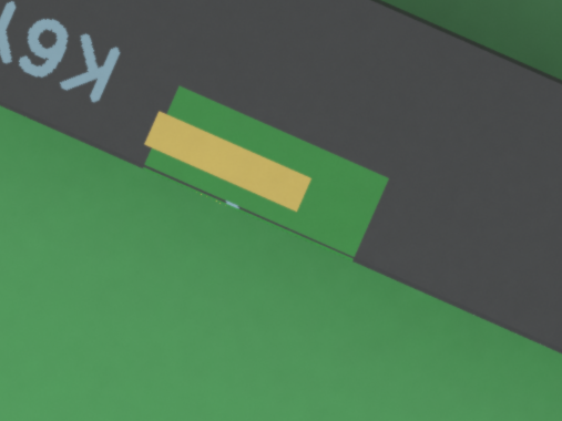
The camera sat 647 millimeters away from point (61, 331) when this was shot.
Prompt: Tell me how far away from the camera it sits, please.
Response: 647 millimeters

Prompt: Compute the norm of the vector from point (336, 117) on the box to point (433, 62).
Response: ~20 millimeters

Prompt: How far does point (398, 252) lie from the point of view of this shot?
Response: ~605 millimeters

